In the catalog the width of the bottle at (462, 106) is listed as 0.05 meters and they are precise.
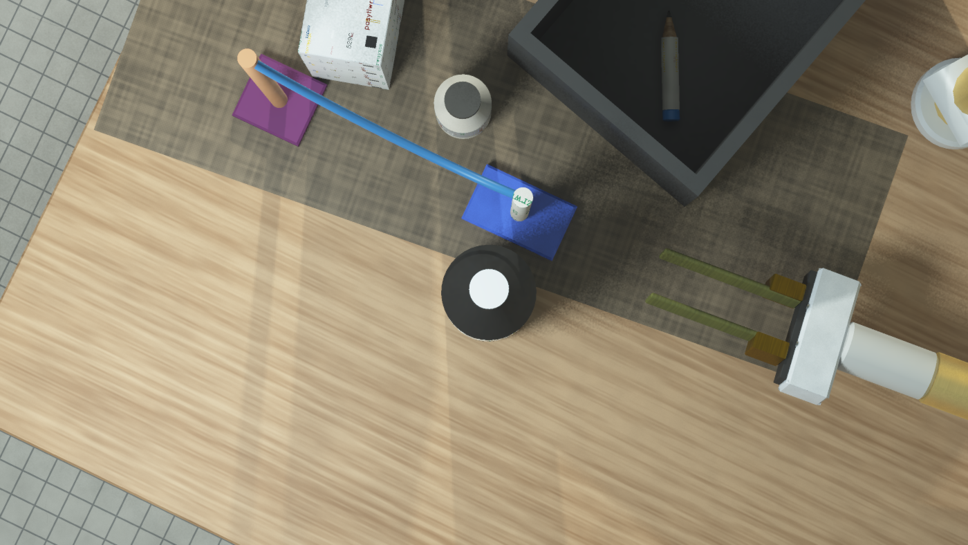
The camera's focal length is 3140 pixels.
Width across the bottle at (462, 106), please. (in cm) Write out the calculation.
Physical span = 5.0 cm (from the question)
There's nothing to calculate: the width is 5.0 cm.
